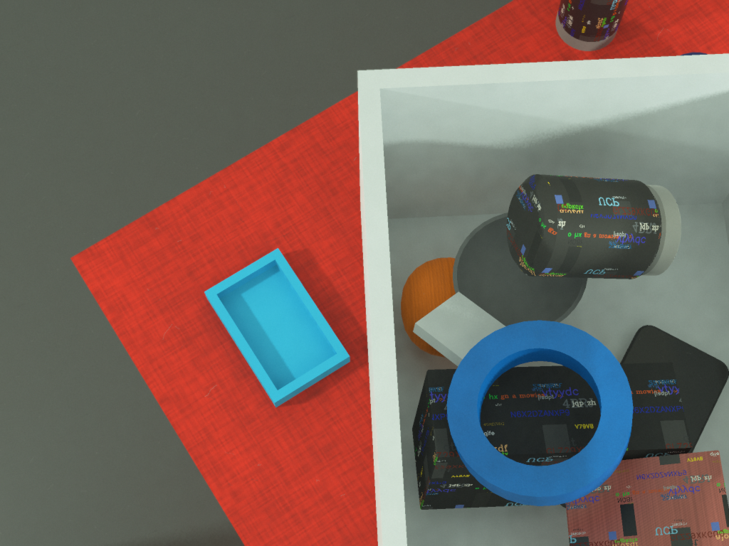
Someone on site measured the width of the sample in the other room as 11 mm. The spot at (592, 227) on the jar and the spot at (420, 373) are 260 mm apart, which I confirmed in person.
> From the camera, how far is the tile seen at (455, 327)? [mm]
approximately 1016 mm
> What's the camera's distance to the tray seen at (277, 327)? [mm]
approximately 1157 mm
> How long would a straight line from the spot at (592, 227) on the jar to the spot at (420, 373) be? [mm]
260 mm
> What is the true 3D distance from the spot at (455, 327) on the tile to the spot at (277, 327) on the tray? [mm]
approximately 215 mm
